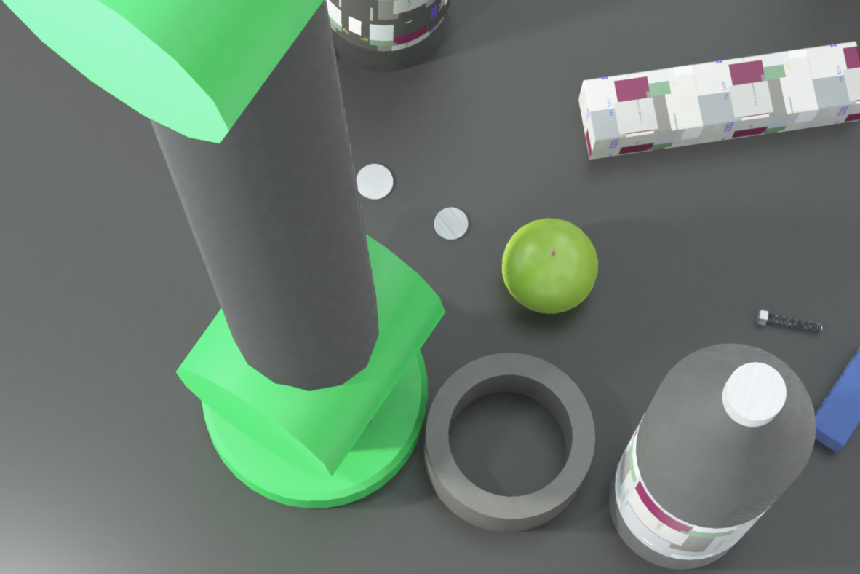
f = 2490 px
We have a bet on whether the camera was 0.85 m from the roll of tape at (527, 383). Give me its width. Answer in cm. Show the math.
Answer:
Depth ≈ 151.7 cm
Edge pixels: (425, 430), (592, 454)
Span in the image = √((592 - 425)² + (454 - 430)²) = 169 px
Actual span = depth × span in the image / focal length = 151.7 × 169 / 2490 = 10.3 cm
